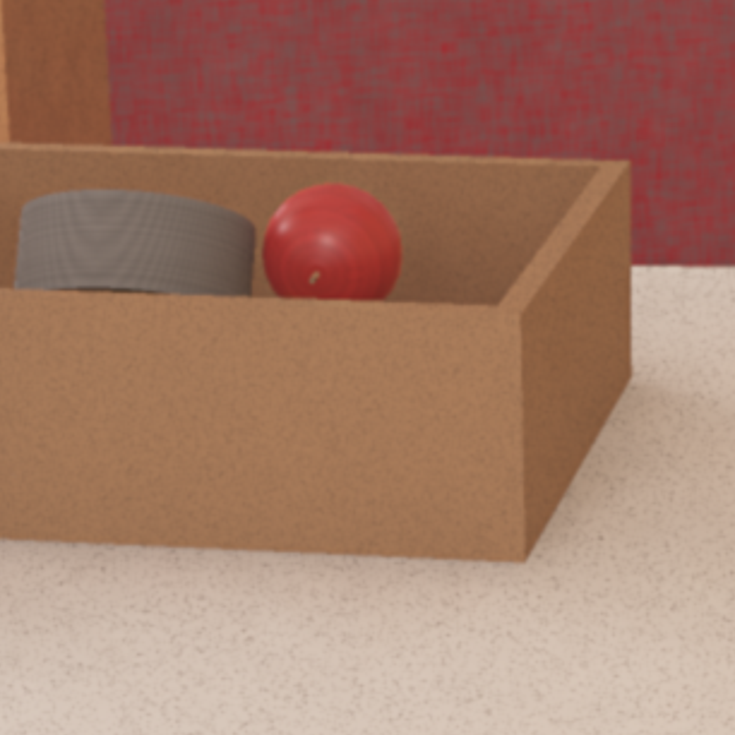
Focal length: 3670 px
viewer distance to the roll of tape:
1.74 metres
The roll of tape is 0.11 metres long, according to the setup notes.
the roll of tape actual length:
0.11 metres
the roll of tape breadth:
0.05 metres
